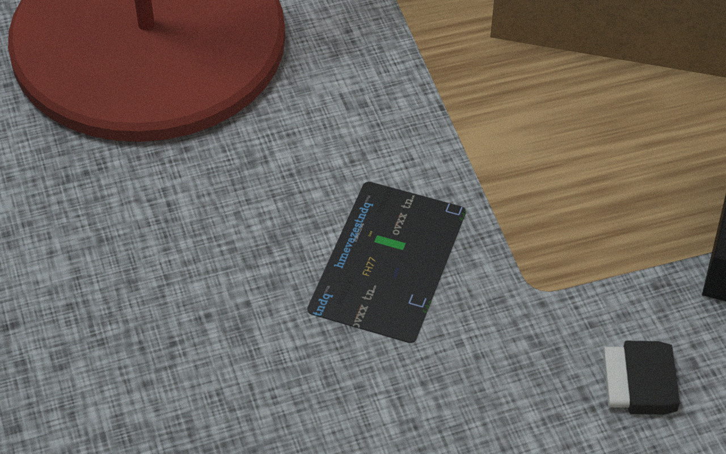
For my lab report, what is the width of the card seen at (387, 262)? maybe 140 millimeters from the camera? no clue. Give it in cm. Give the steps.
Depth ≈ 73.4 cm
Edge pixels: (337, 241), (439, 281)
Apparent size = √((439 - 337)² + (281 - 241)²) = 110 px
Focal length ≈ 1520 px
Actual size = depth · apparent size / focal length = 73.4 · 110 / 1520 = 5.3 cm
